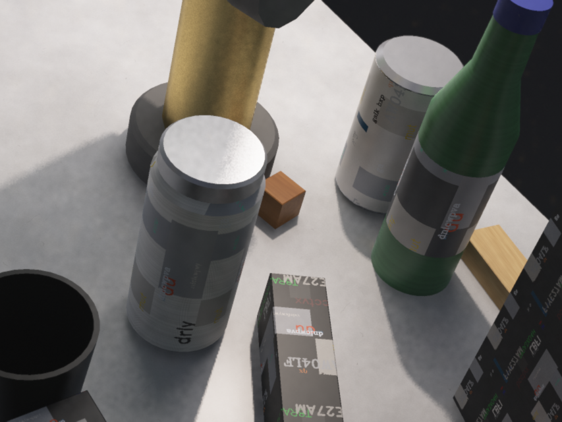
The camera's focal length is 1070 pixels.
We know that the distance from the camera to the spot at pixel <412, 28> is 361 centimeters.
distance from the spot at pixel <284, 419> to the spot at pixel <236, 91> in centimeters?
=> ~33 centimeters
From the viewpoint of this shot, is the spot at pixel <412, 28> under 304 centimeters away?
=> no
